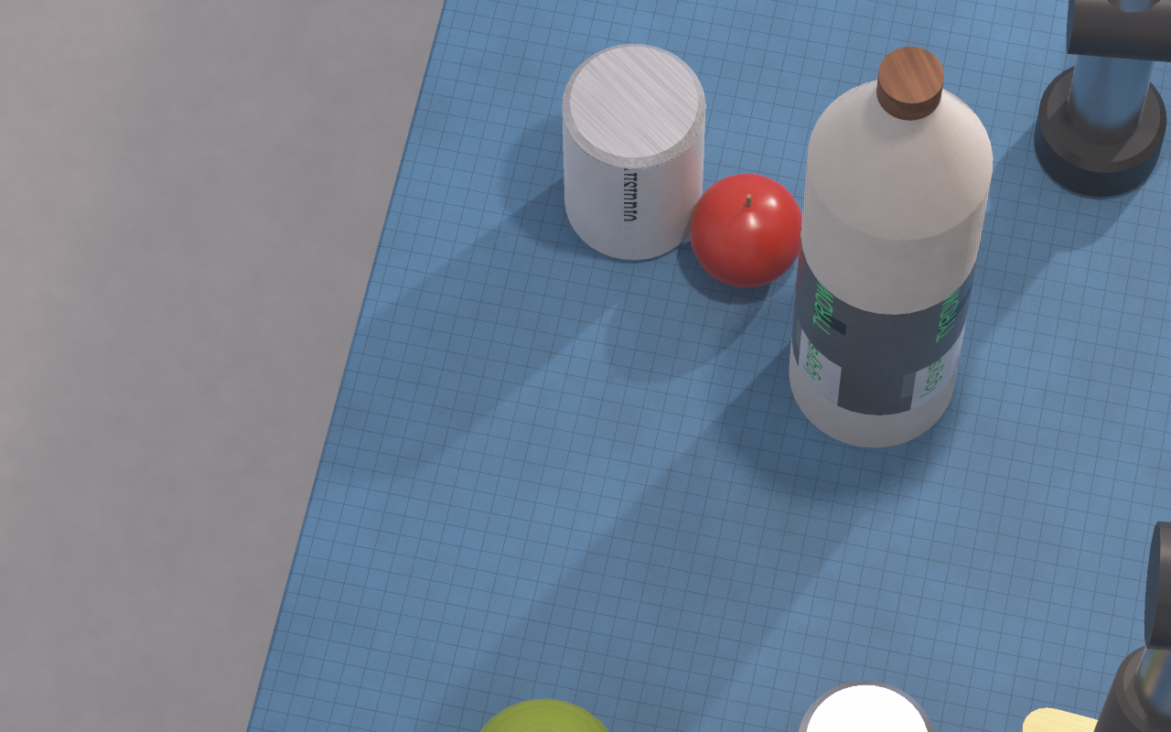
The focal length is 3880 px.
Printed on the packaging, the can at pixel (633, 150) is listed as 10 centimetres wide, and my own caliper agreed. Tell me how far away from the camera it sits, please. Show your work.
Physical size = 10.0 cm (from the question)
Opposite edges: (564, 152), (703, 152)
Apparent size = 703 - 564 = 139 px
Depth = focal length * physical size / apparent size = 3880 * 10.0 / 139 = 279.1 cm
